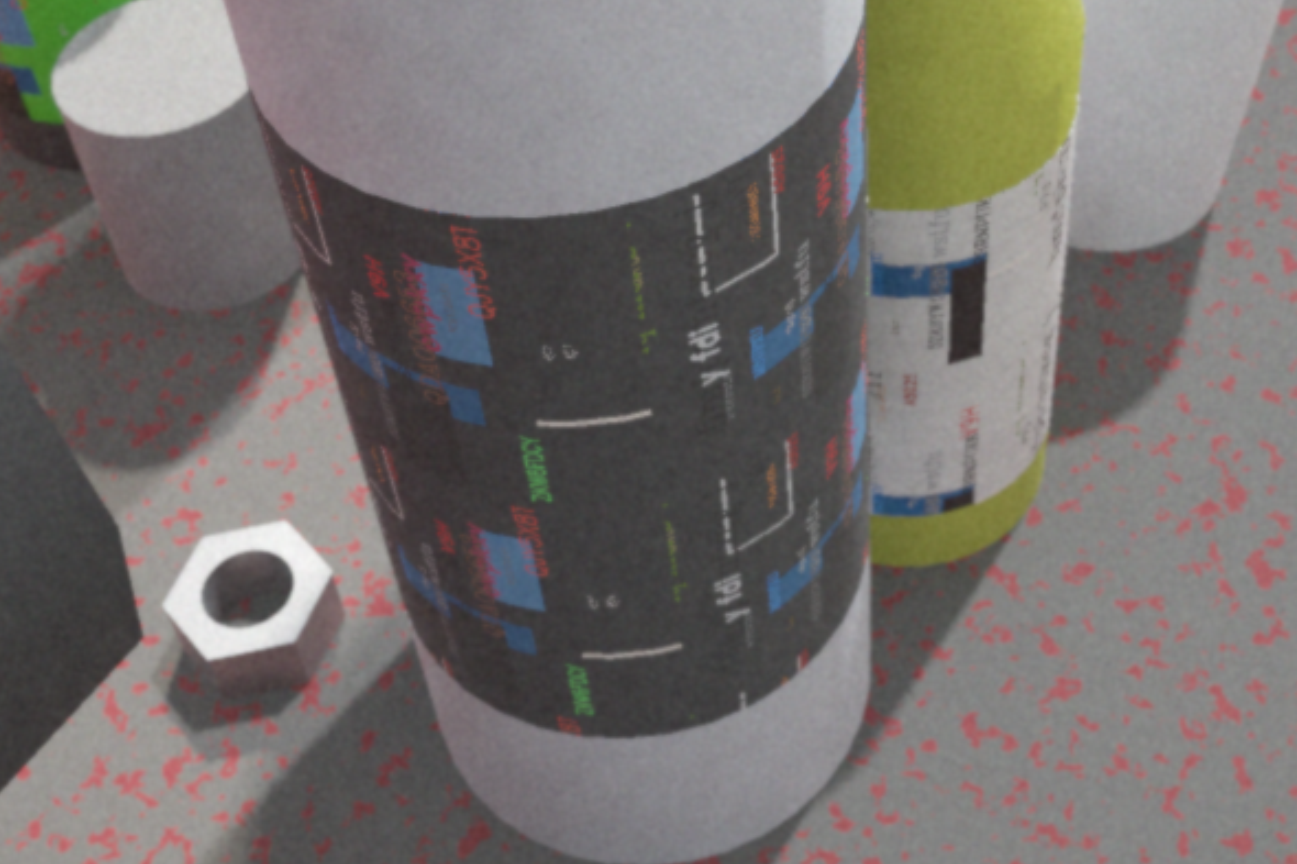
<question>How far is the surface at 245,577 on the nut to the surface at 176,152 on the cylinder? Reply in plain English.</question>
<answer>Straight line: 83 mm.</answer>
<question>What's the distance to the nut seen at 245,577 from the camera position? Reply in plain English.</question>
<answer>Close to 366 mm.</answer>
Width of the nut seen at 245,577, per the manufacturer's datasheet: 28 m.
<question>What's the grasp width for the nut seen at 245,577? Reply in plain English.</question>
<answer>I think there's been a mix-up: it looks like 28 mm, not 28 m.</answer>
